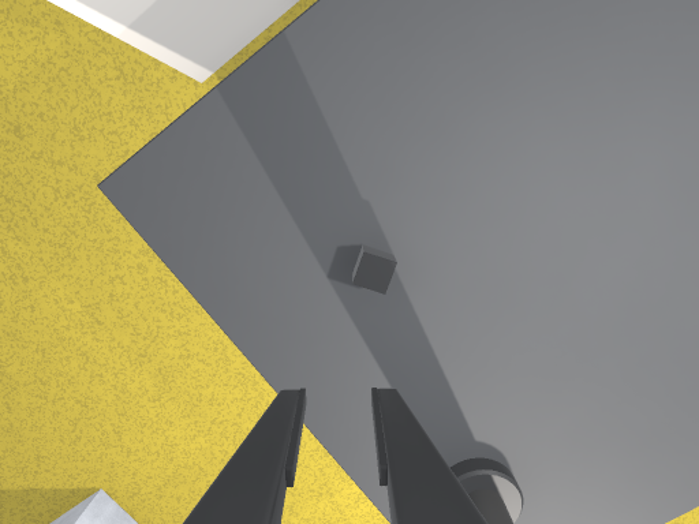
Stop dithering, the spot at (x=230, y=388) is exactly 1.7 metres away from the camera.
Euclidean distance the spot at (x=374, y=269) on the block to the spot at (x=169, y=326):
1.45 metres
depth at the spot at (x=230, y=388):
1.7 metres
